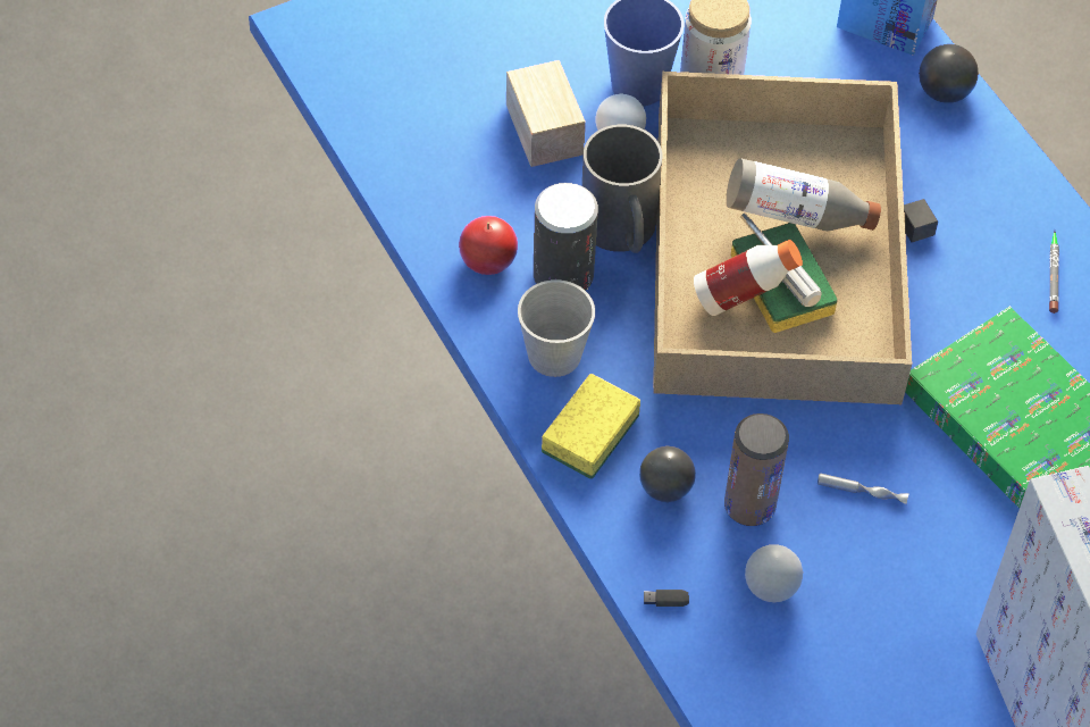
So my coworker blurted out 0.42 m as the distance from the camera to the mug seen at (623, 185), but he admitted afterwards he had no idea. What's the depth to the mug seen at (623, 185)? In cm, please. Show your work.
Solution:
Physical size ≈ 13.7 cm
Endpoints: (616, 251), (624, 125)
Size in the image = √((624 - 616)² + (251 - 125)²) = 126 px
Focal length ≈ 2430 px
Depth = focal length × physical size / size in the image = 2430 × 13.7 / 126 = 264.2 cm
